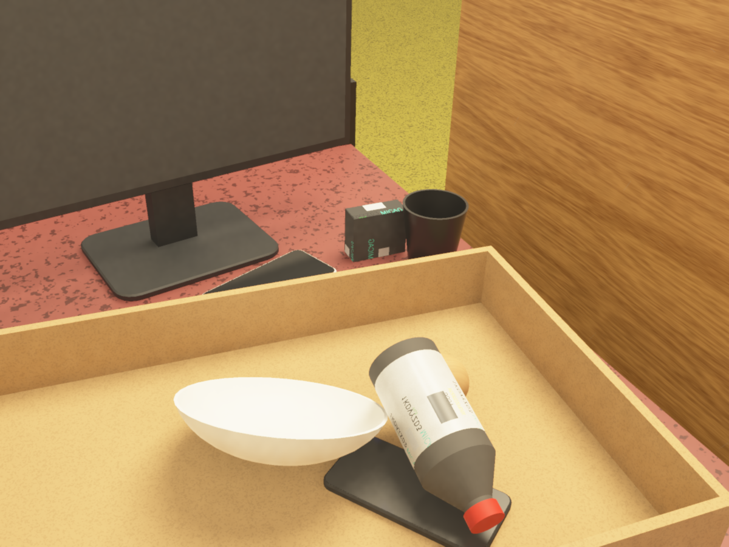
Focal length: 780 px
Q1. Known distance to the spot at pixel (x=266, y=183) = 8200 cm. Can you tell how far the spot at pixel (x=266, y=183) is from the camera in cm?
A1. I think there's been a mix-up: it looks like 119.5 cm, not 8200 cm.

